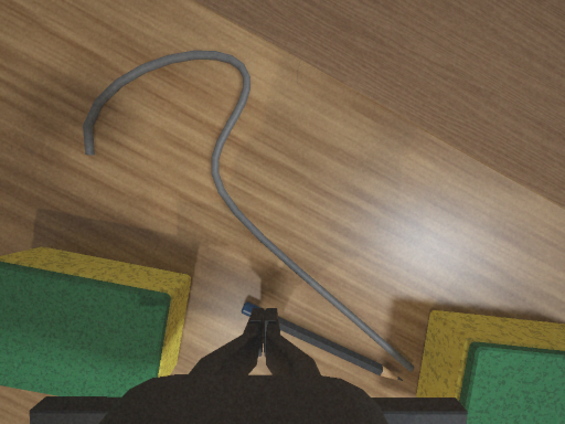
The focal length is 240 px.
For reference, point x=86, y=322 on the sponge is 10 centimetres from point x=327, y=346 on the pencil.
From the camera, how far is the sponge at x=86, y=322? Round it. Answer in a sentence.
It's 9 centimetres away.
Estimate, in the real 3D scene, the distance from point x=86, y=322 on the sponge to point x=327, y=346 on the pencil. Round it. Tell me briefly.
10 centimetres
